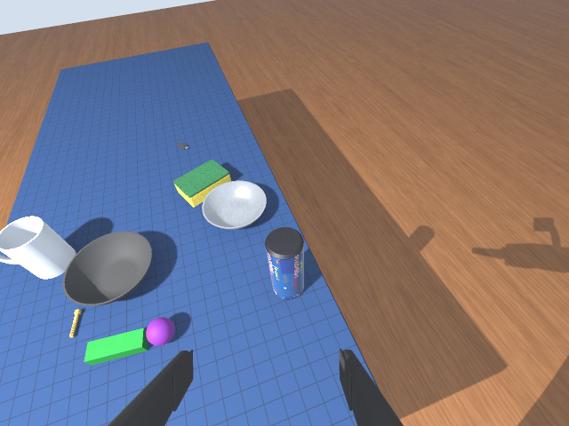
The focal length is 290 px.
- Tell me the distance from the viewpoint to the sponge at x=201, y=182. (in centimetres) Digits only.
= 62.5
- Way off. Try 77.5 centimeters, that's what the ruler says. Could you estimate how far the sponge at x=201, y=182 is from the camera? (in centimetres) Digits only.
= 77.5
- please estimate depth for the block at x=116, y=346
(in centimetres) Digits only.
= 53.4
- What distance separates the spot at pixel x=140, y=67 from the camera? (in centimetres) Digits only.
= 137.6
